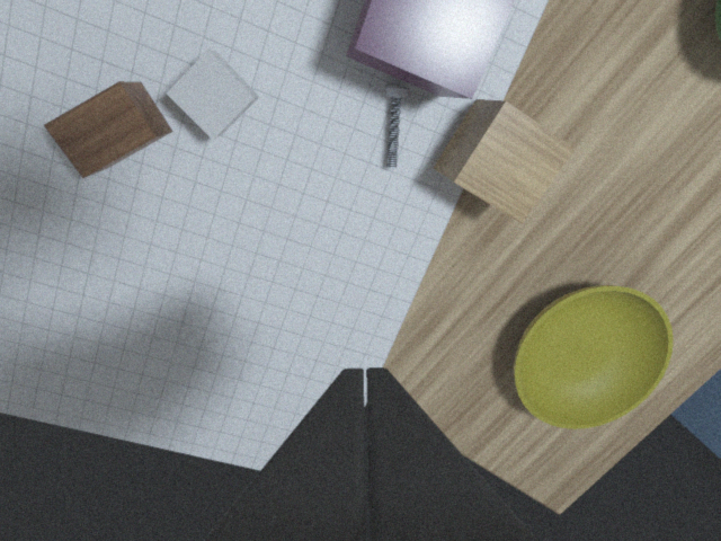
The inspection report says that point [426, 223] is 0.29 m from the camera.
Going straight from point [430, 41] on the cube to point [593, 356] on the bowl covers 0.24 m.
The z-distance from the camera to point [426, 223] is 0.29 m.
